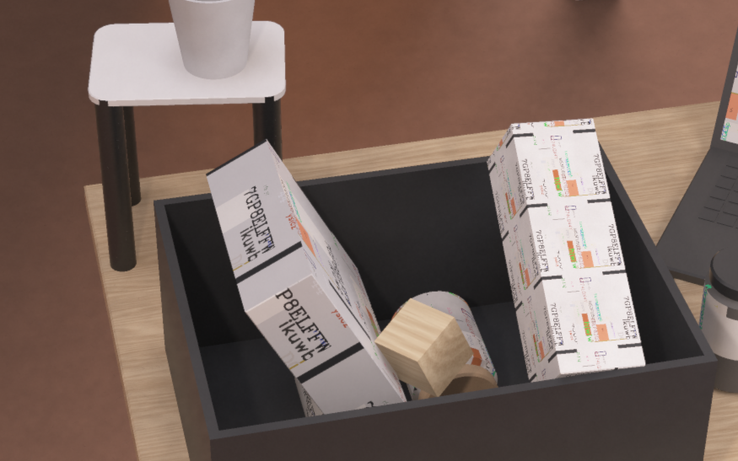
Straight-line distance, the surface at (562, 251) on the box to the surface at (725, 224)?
I'd say 0.42m.
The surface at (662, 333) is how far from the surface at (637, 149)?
Looks like 0.44m.
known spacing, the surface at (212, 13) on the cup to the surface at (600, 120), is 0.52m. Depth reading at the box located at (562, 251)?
1.58m from the camera.
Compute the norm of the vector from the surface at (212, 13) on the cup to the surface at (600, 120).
Straight line: 0.52m.
